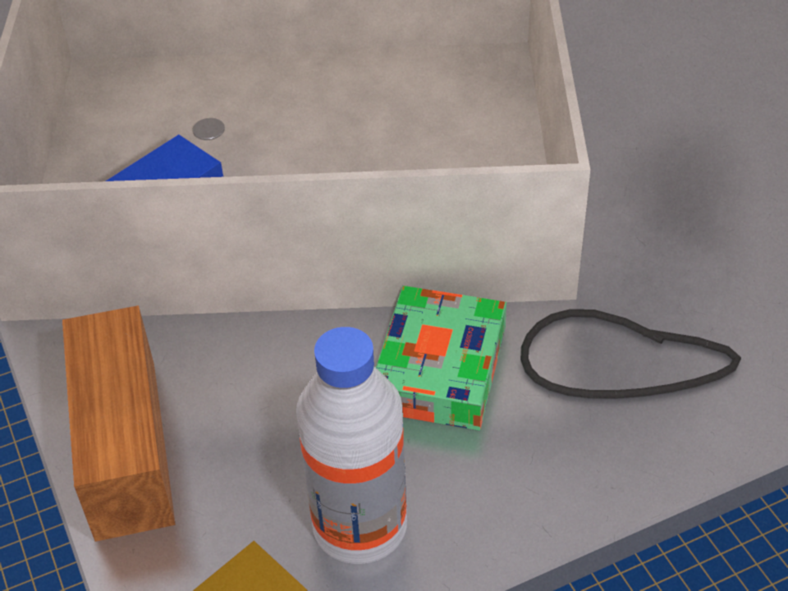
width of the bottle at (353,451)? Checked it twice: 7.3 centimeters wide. The bottle at (353,451) has a width of 7.3 centimeters.
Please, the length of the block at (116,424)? The longest visible dimension of the block at (116,424) is 18.9 centimeters.
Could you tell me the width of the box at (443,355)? The span of the box at (443,355) from edge to edge is 9.8 centimeters.
